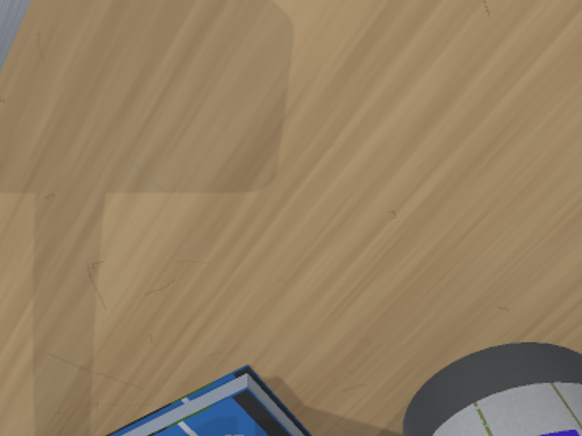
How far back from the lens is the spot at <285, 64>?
10.5 cm.
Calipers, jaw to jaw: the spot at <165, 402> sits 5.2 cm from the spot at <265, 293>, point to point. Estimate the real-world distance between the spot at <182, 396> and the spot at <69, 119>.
9.1 cm.
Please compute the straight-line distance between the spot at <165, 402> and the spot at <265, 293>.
5.2 cm.
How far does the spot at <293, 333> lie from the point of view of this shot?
14.3 cm.
